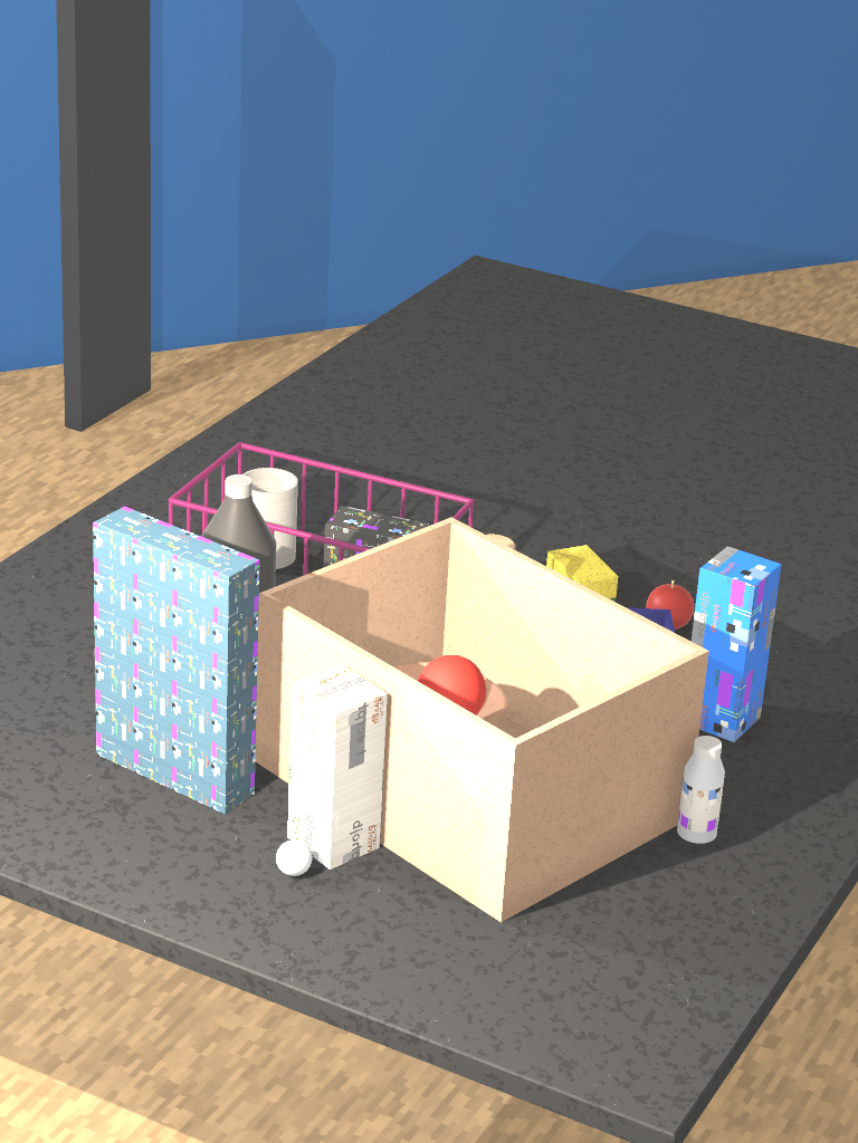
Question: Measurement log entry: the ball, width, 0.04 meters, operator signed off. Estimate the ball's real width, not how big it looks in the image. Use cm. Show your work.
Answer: True size ≈ 4.0 cm (given)
No estimate is needed, so the answer is 4.0 cm.
